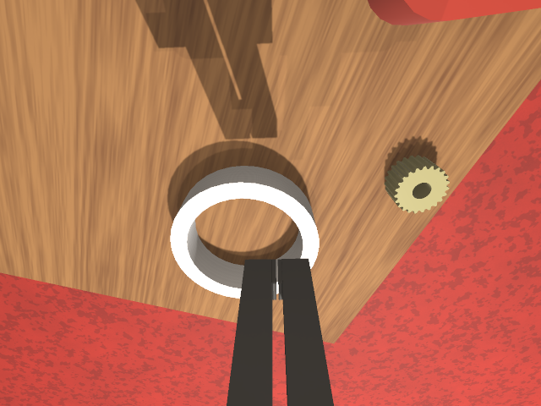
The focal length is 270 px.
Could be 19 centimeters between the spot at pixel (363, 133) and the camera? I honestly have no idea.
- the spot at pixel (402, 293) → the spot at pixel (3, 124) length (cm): 31
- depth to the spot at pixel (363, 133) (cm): 17
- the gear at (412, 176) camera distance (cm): 16
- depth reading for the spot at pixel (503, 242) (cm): 21
